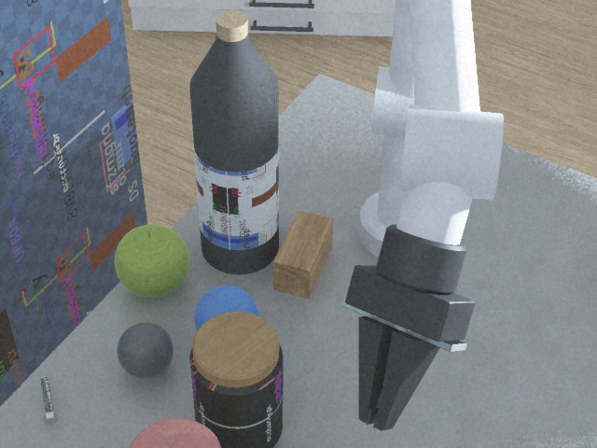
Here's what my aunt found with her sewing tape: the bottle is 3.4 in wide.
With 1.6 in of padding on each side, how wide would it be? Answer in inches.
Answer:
It works out to 6.6 in.
